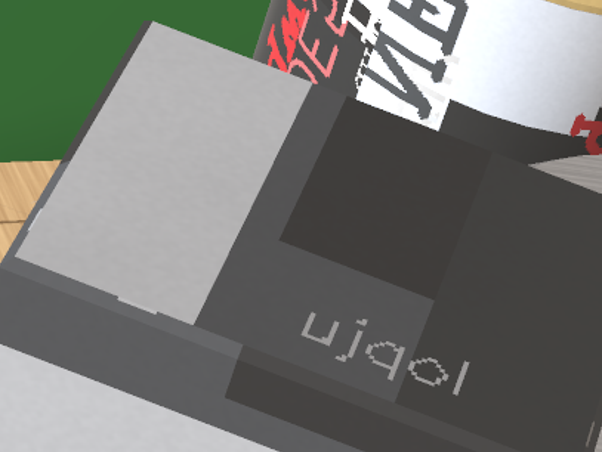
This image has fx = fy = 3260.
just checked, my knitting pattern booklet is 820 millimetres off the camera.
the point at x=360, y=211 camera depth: 248 millimetres.
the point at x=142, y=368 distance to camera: 235 millimetres.
